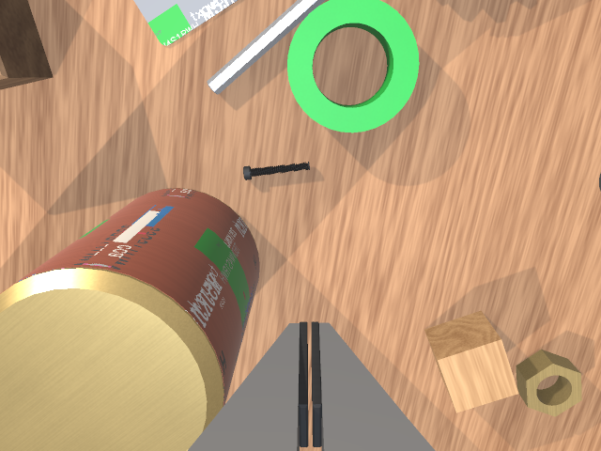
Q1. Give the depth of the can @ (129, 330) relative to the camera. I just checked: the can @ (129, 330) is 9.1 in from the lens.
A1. 9.1 in.

